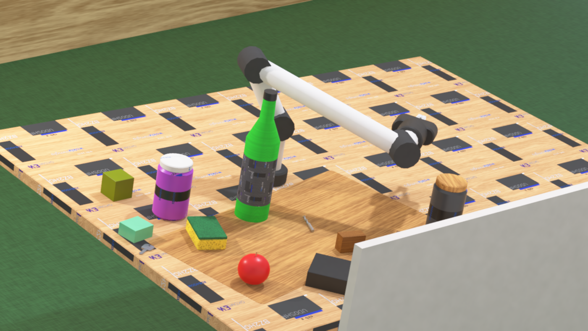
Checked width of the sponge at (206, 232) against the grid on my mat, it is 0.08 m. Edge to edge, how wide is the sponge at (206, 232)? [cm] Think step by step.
Real size ≈ 8.0 cm, as given
There's nothing to calculate: the width is 8.0 cm.
